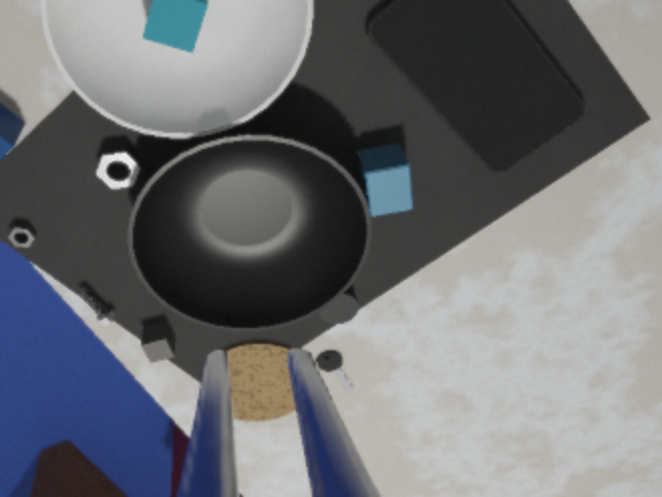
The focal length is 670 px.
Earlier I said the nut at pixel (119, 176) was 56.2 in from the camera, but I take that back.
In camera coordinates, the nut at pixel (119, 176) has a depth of 17 in.
